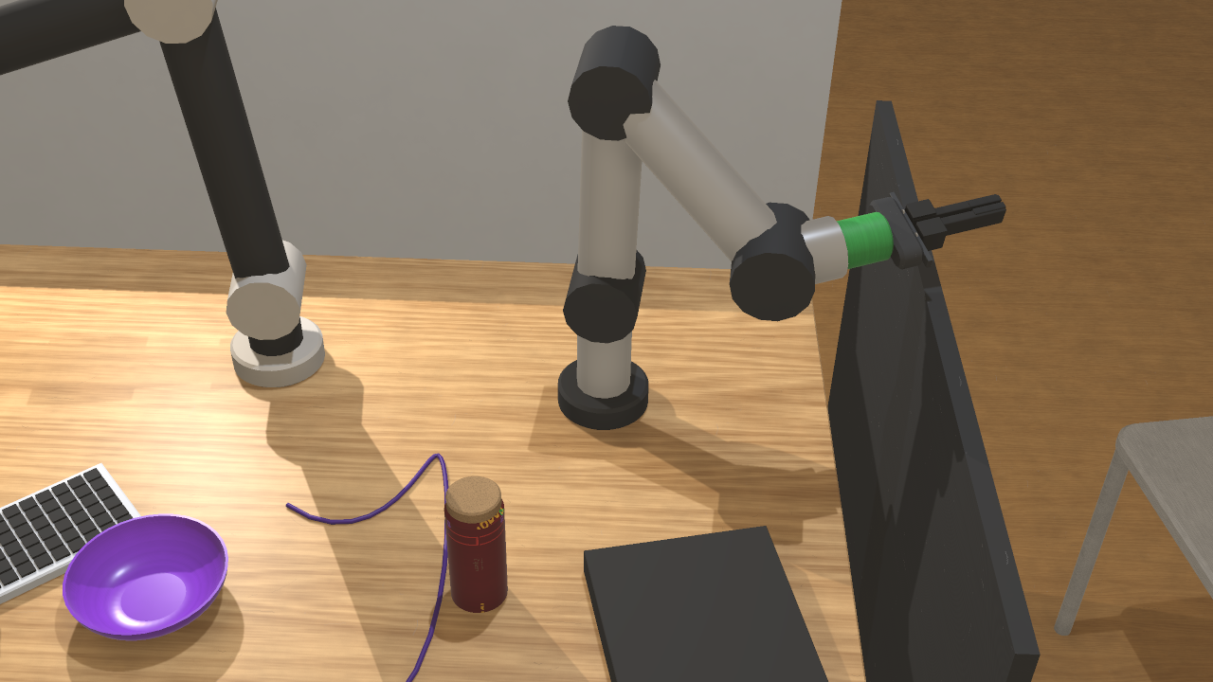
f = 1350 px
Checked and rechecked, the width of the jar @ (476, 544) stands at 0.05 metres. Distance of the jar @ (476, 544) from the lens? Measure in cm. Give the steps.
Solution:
Physical size = 5.0 cm (given)
Opposite edges: (447, 545), (505, 543)
Size in the image = √((505 − 447)² + (545 − 543)²) = 58 px
Depth = focal length × physical size ÷ size in the image = 1350 × 5.0 ÷ 58 = 116.4 cm
